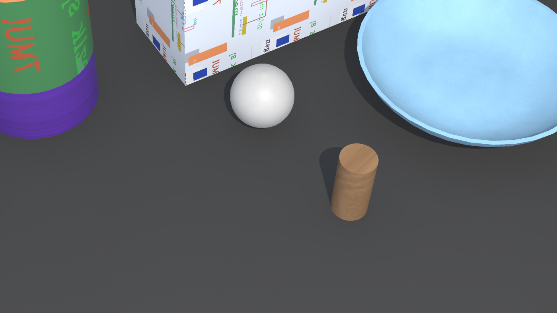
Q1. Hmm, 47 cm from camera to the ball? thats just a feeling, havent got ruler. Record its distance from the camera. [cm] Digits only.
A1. 55.1

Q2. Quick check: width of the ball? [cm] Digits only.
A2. 3.9

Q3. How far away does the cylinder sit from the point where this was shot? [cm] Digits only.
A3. 51.2

